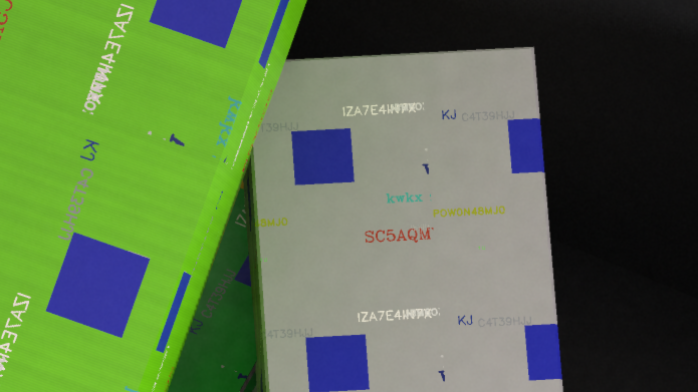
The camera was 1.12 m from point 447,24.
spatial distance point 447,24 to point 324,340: 0.11 m.
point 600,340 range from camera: 1.16 m.
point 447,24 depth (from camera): 1.12 m.
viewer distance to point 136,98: 0.99 m.
